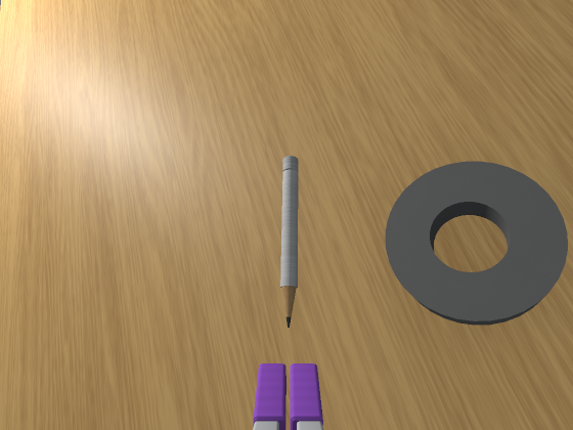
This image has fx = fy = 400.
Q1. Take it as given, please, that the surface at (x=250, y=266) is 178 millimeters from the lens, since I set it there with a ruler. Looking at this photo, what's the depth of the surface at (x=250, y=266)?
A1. 178 millimeters

